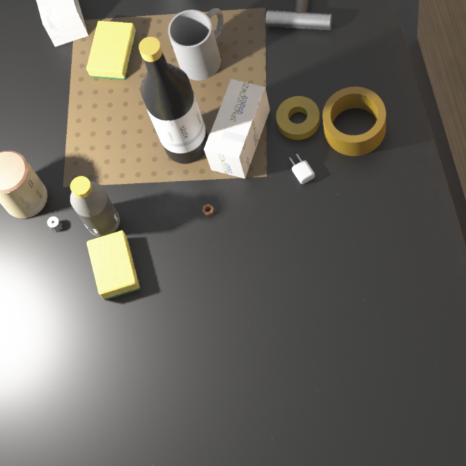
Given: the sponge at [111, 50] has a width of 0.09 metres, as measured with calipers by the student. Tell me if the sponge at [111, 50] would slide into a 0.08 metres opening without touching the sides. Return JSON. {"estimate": false}
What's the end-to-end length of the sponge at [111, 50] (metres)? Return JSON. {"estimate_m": 0.13}
